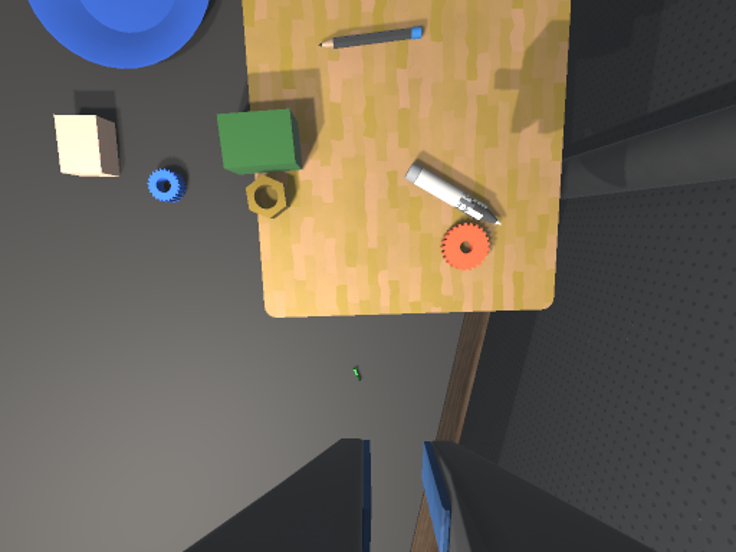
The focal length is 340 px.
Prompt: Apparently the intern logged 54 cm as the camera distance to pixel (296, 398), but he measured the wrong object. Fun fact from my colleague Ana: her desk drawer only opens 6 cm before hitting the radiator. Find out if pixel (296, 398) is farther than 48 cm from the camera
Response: nope

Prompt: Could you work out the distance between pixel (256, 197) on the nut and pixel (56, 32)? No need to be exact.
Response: 24 cm

